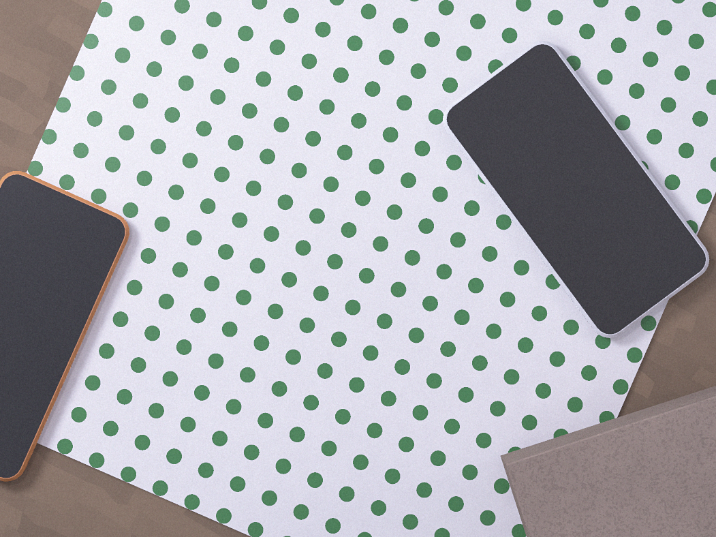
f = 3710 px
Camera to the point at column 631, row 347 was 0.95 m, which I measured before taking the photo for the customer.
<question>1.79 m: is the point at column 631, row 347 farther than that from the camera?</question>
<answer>No</answer>
